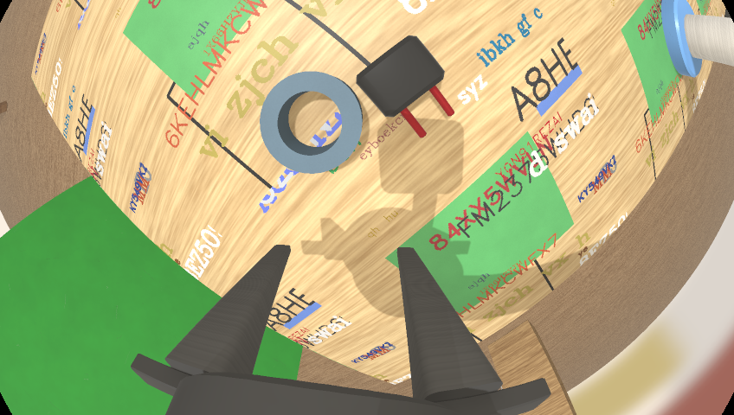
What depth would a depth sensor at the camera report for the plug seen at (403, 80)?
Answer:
Somewhere near 10.6 cm.
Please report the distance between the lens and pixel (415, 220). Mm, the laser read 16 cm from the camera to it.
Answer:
From what you told me, 16 cm.
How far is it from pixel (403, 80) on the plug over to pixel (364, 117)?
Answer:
I get 3.3 cm.
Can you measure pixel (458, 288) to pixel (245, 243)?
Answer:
It comes to 16.6 cm.
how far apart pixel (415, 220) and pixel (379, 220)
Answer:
2.3 cm
